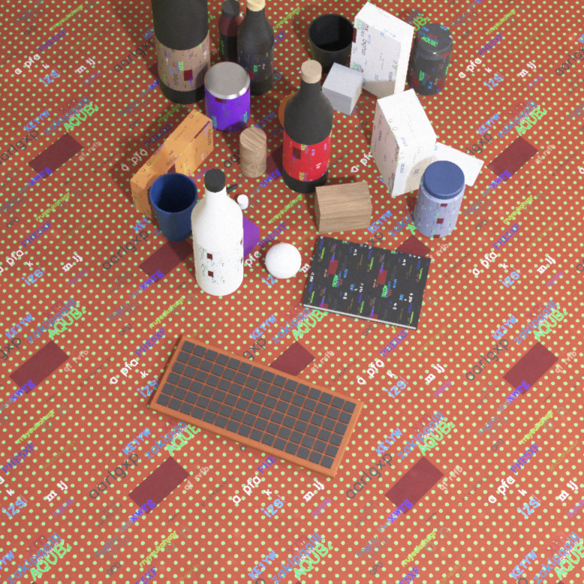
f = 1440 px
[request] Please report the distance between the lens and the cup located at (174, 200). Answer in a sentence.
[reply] I'd say 2.31 metres.
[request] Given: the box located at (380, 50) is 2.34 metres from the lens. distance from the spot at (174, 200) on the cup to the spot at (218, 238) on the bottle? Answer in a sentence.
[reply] It comes to 0.22 metres.
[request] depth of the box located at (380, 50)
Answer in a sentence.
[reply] I'll go with the given 2.34 metres.
